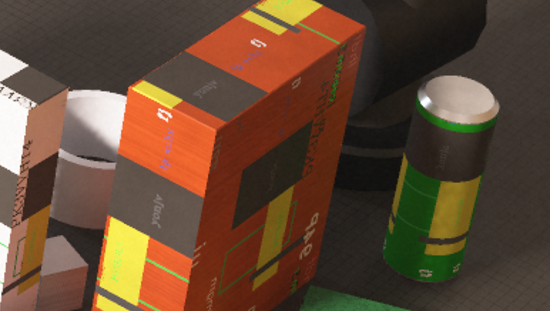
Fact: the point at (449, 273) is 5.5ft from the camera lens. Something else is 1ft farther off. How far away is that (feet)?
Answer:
6.5ft
